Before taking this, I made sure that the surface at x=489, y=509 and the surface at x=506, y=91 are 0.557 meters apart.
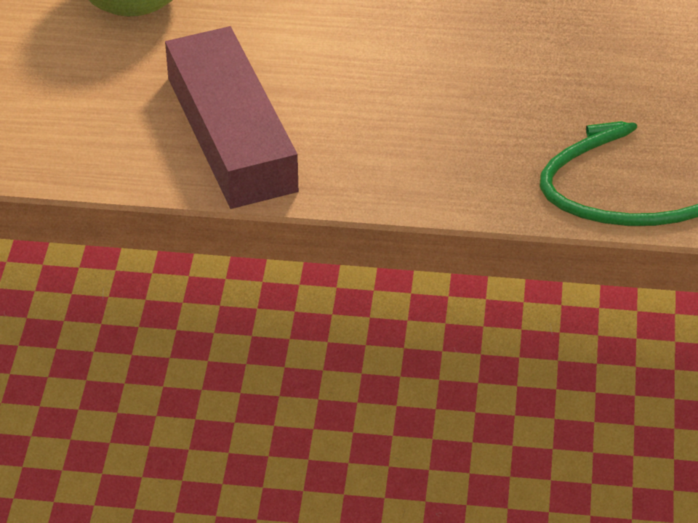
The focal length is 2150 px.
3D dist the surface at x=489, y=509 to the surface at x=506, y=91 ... 0.557 meters
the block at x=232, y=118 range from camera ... 0.83 meters
